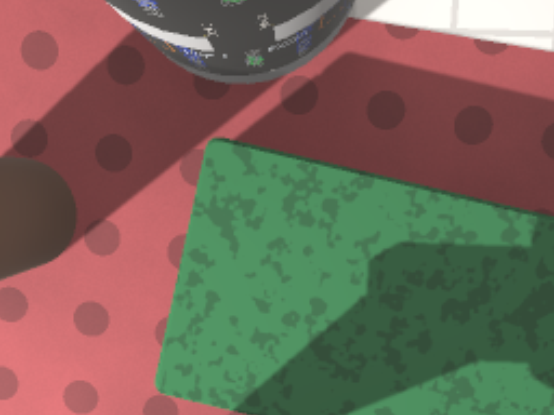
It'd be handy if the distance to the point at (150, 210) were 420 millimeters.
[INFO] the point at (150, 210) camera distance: 183 millimeters
